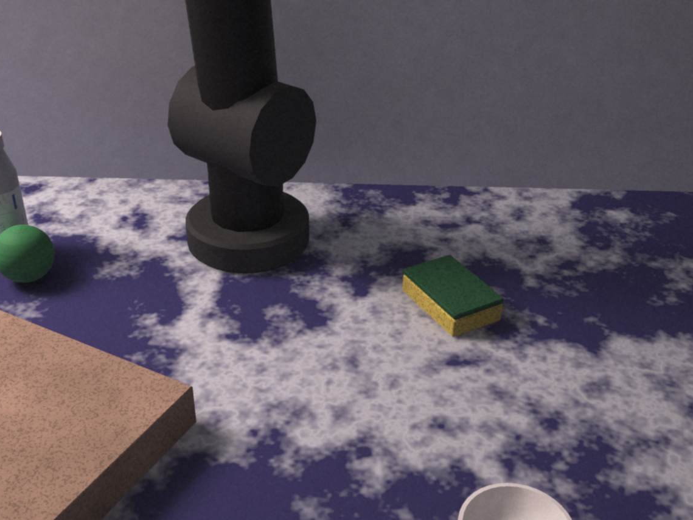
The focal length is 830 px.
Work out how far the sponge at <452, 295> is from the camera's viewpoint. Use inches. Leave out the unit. 30.6
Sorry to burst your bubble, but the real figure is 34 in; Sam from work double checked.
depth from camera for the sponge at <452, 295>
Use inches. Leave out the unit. 34
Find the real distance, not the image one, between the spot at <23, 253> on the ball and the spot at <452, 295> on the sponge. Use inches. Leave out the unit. 17.8
